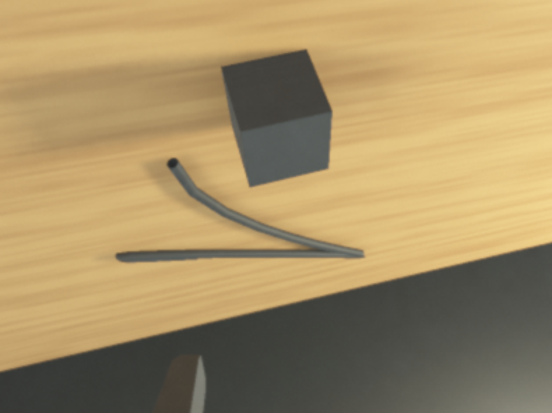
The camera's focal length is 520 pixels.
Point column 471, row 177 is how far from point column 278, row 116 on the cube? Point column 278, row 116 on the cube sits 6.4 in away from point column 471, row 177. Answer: Measured in 3D, the distance from point column 278, row 116 on the cube to point column 471, row 177 is 6.4 in.
